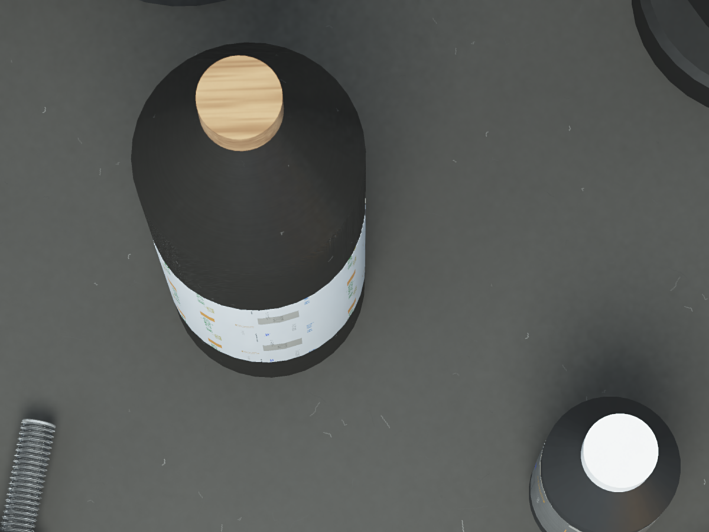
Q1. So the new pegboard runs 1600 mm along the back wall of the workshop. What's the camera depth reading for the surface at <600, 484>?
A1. About 1078 mm

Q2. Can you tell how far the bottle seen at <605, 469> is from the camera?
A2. About 1072 mm

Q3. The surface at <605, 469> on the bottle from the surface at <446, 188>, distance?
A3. About 209 mm

